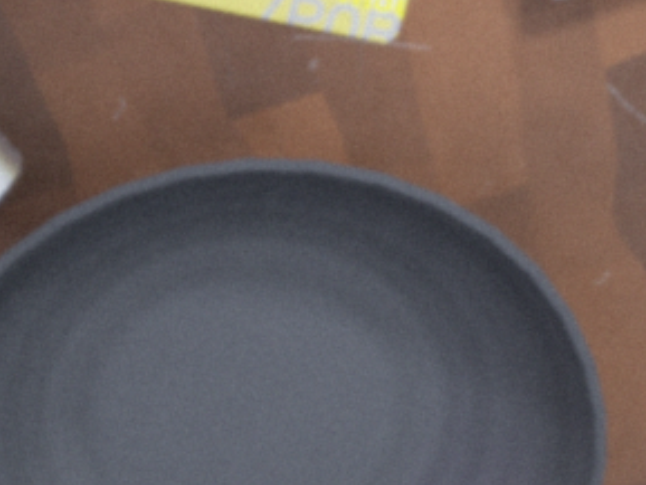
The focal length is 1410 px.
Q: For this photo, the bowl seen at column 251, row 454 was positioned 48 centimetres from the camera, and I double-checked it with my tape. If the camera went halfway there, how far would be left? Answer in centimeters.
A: Going by the figure you gave, it's 24 centimeters.
